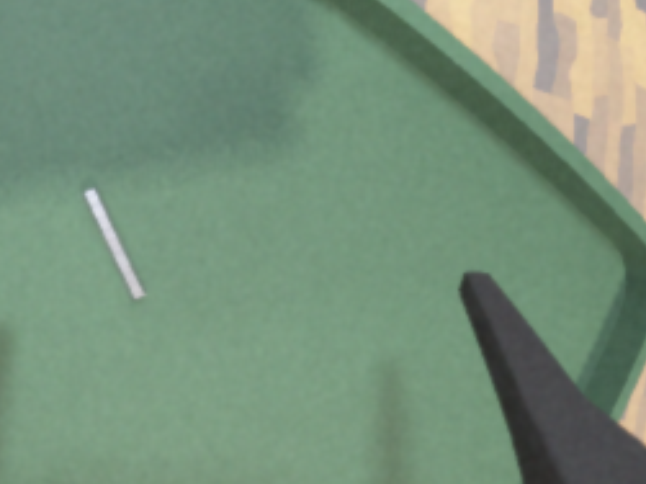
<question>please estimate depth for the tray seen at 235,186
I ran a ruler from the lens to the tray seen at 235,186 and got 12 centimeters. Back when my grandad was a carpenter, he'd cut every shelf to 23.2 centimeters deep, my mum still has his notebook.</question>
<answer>12 centimeters from the camera.</answer>
